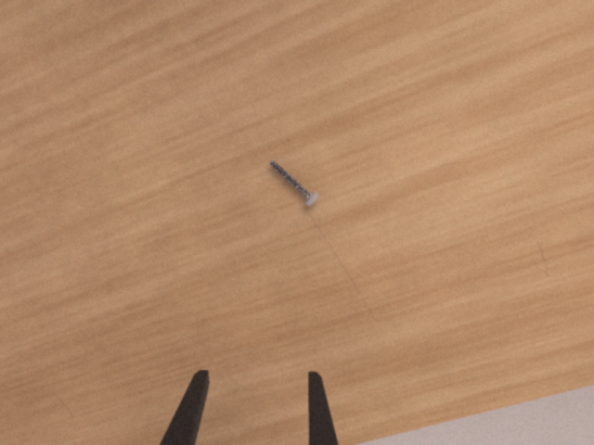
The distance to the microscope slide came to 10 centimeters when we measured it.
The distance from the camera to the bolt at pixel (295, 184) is 21.9 centimeters.
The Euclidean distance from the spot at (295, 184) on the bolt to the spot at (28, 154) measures 12.1 centimeters.
